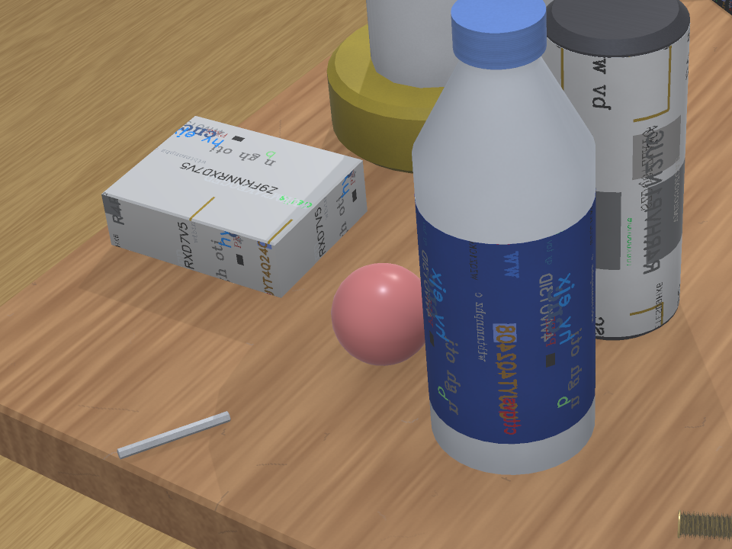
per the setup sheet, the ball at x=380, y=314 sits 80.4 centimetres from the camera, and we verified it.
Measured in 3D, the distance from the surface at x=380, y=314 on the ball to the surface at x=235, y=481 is 10.1 centimetres.
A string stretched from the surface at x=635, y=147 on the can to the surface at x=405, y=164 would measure 21.4 centimetres.
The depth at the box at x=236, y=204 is 89.4 centimetres.
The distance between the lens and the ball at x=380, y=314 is 80.4 centimetres.
